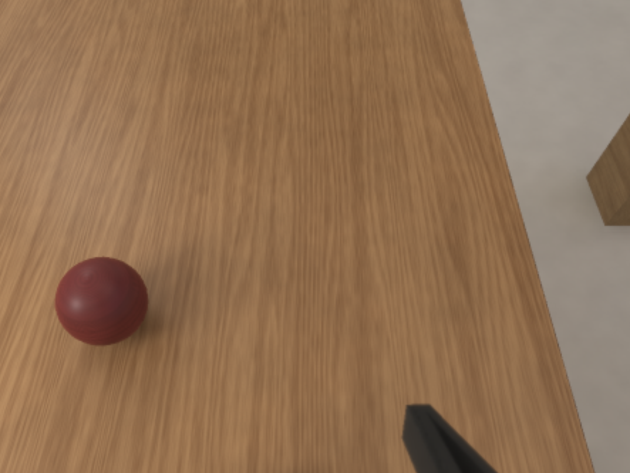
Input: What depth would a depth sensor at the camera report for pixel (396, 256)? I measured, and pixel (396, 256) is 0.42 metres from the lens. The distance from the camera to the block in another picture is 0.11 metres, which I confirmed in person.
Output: 0.42 metres
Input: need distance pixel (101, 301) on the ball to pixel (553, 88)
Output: 1.983 metres
